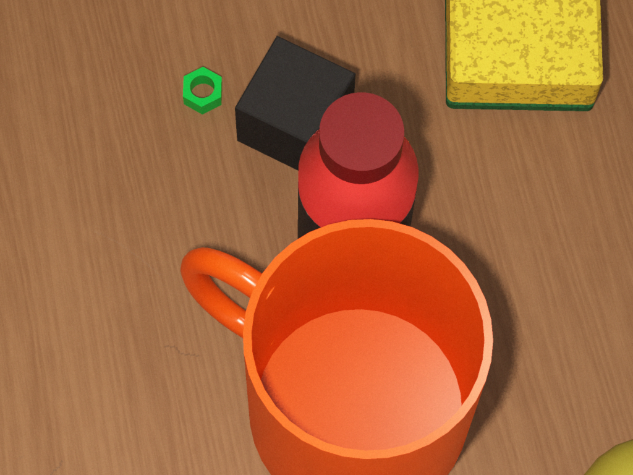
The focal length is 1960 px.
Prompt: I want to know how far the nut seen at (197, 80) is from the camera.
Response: approximately 32.7 inches

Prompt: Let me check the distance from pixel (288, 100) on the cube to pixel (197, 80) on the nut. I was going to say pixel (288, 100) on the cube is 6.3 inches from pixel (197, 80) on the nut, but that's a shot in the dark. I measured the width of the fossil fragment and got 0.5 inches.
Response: approximately 2.2 inches

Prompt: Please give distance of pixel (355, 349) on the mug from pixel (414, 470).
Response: approximately 3.6 inches

